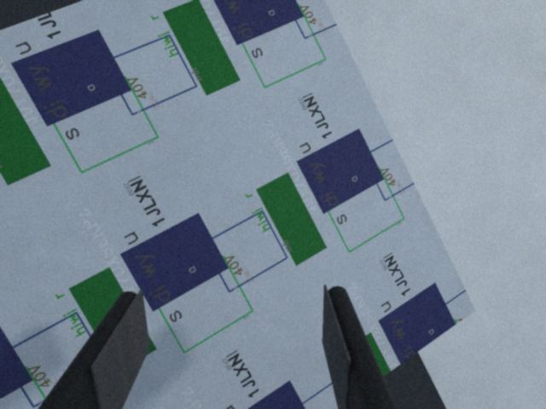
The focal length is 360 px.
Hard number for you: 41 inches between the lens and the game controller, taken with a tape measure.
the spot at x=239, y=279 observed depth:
6.3 inches
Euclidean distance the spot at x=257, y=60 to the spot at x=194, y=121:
1.6 inches
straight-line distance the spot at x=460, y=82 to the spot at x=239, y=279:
6 inches
